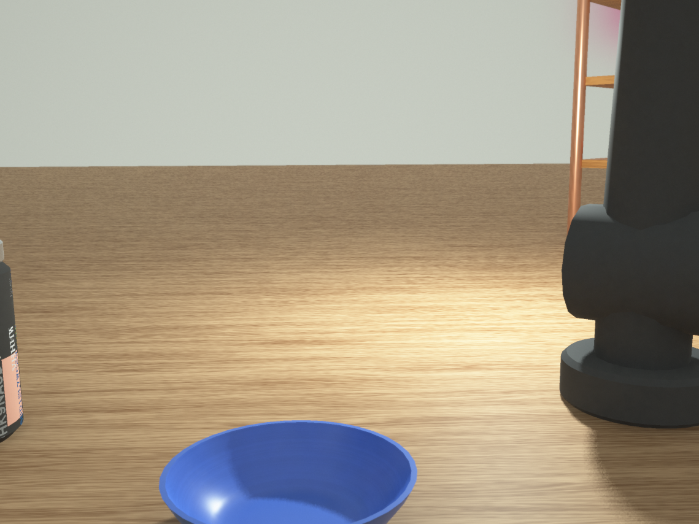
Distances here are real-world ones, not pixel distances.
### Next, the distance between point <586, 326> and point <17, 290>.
709 mm

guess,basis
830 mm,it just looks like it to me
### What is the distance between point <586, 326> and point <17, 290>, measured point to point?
709 mm

